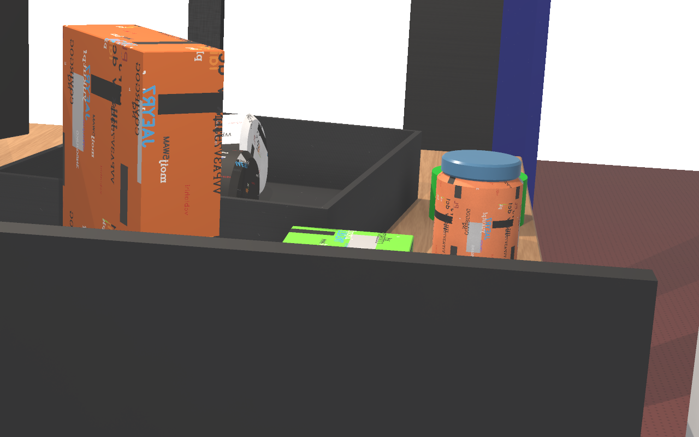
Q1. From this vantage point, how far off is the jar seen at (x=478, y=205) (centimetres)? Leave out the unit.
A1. 113.6

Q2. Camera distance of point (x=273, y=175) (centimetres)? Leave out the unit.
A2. 147.3

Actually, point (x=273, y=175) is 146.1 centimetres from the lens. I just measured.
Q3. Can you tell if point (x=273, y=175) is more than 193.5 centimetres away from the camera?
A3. No.

